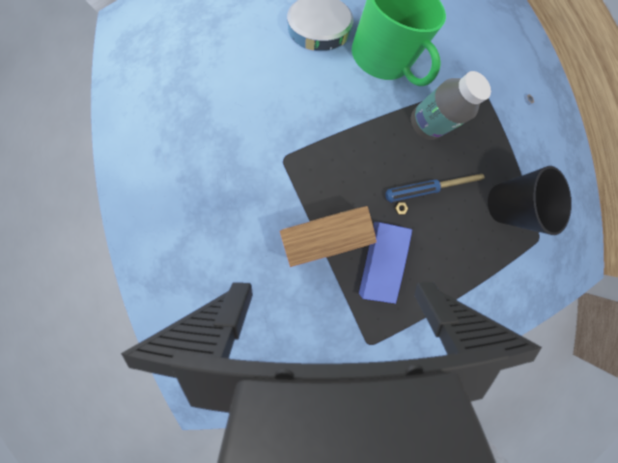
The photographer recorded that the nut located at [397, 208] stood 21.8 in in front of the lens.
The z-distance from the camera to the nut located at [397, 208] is 21.8 in.
